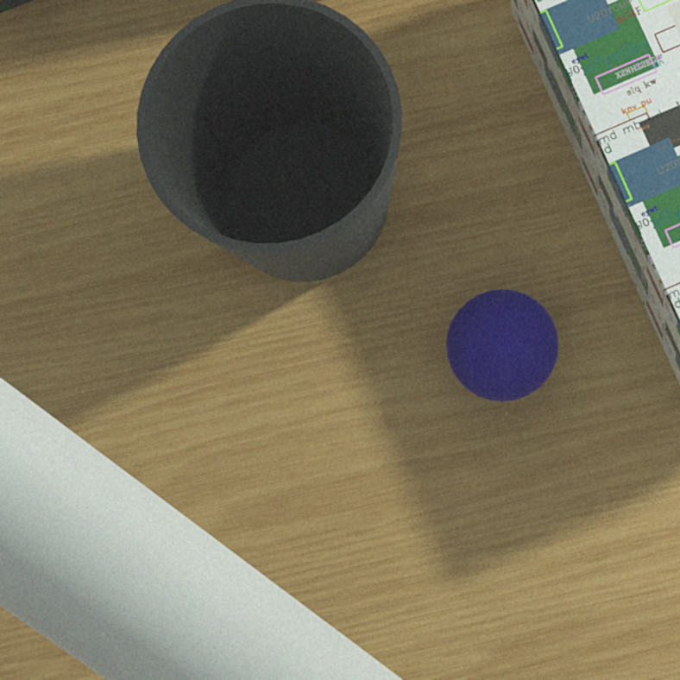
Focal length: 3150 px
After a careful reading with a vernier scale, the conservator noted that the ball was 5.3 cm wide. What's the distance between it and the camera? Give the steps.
Physical size ≈ 5.3 cm (your figure)
Opposite edges: (446, 345), (557, 345)
Size in the image = 557 − 446 = 111 px
Depth = focal length × physical size ÷ size in the image = 3150 × 5.3 ÷ 111 = 150.4 cm
